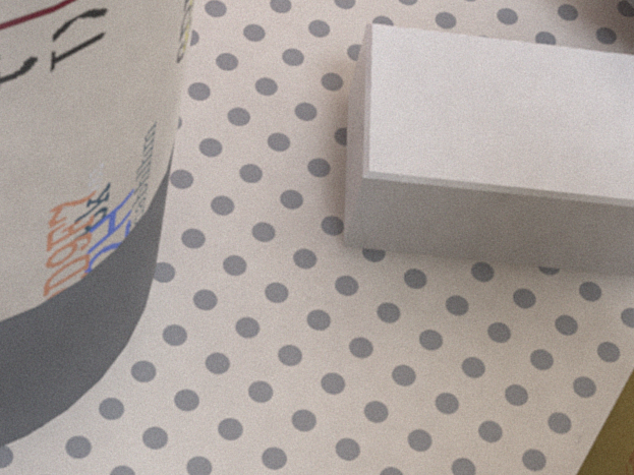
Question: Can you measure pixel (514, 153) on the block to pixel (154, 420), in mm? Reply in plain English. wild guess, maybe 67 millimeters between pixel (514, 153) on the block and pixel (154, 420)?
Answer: Roughly 73 millimeters in a straight line.

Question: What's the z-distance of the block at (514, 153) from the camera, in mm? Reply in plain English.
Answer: Close to 351 millimeters.

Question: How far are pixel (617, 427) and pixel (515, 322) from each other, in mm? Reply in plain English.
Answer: They're about 51 millimeters apart.

